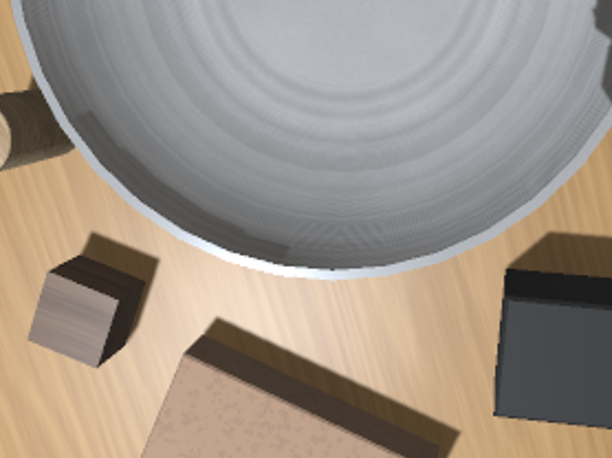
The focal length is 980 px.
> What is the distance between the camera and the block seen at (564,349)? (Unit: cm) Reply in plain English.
About 28.5 centimetres.
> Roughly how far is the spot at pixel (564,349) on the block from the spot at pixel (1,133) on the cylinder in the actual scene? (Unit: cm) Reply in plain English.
Roughly 17.7 centimetres.
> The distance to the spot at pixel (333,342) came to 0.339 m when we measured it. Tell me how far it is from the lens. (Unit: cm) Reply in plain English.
The camera is 33.9 centimetres from the spot at pixel (333,342).
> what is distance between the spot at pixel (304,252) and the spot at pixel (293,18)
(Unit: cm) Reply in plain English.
Straight line: 7.7 centimetres.
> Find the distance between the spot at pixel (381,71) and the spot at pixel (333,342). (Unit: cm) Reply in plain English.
It comes to 9.4 centimetres.
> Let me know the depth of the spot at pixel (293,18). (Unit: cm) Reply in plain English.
The depth is 31.7 centimetres.
